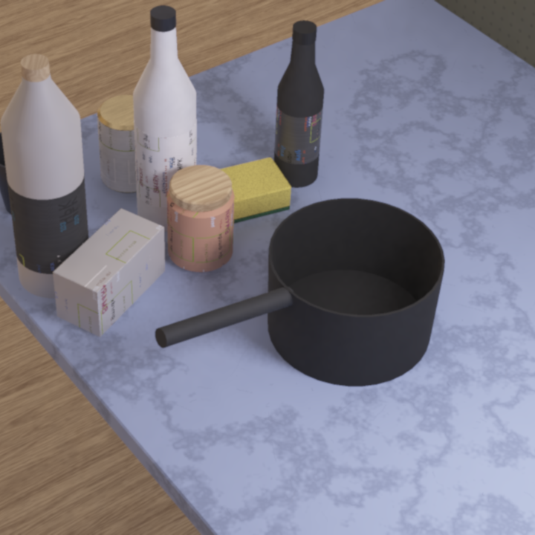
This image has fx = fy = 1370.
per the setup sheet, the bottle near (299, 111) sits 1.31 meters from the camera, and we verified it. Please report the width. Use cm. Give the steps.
Depth ≈ 131.0 cm (given)
Opposite edges: (276, 102), (322, 105)
Apparent span = sqrt((322 - 276)^2 + (105 - 102)^2) = 46 px
Actual span = depth * apparent span / focal length = 131.0 * 46 / 1370 = 4.4 cm
